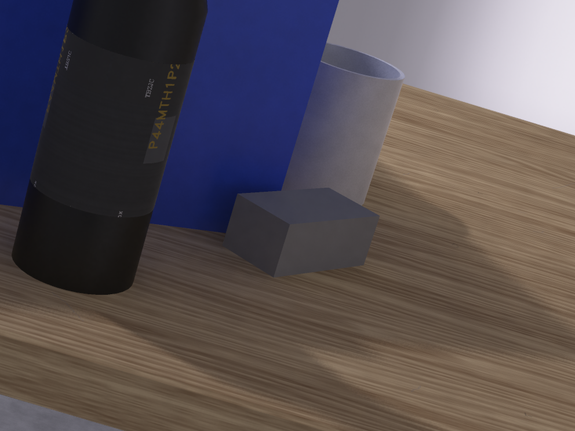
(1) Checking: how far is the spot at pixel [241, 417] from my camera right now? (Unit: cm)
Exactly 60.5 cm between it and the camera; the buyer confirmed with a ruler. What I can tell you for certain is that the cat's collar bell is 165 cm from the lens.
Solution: 60.5
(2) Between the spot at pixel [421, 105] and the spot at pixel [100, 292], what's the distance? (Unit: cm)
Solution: 63.1
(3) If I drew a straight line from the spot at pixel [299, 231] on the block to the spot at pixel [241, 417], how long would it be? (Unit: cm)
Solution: 16.7
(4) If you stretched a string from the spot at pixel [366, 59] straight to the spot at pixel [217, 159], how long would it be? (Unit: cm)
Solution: 19.5
